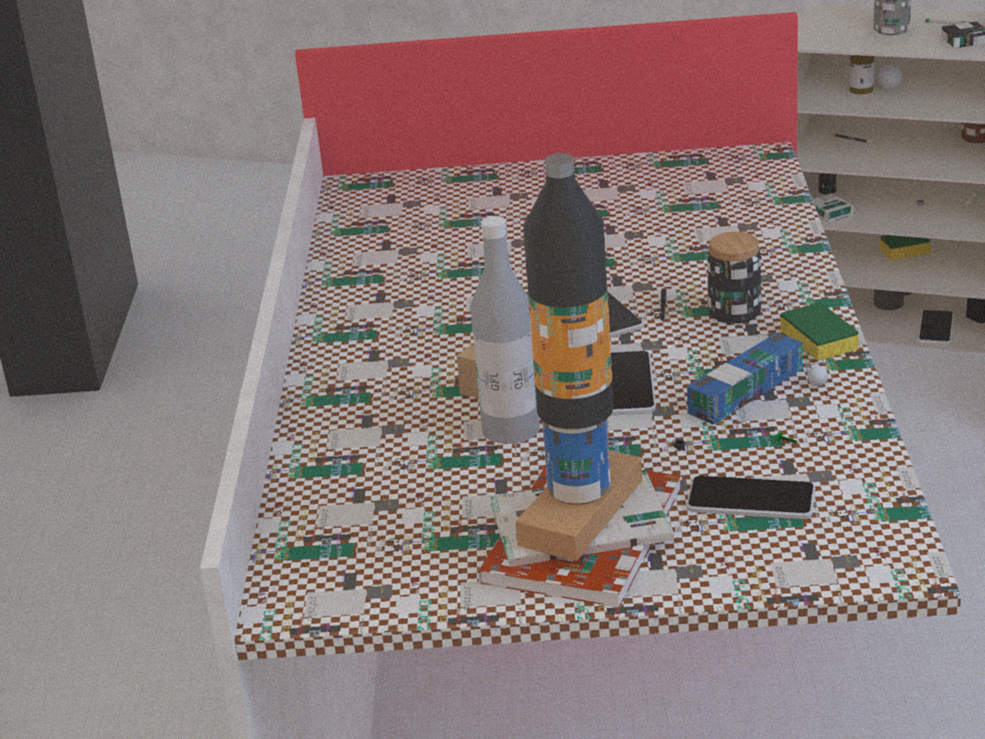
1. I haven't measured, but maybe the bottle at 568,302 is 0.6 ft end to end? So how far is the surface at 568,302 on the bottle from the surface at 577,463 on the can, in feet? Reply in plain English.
A straight line from the surface at 568,302 on the bottle to the surface at 577,463 on the can would be 0.7 ft long.
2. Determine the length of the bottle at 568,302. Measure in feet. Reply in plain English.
Along its longest axis, the bottle at 568,302 measures 1 ft.
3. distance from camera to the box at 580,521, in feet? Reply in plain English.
The z-distance from the camera to the box at 580,521 is 6.8 ft.
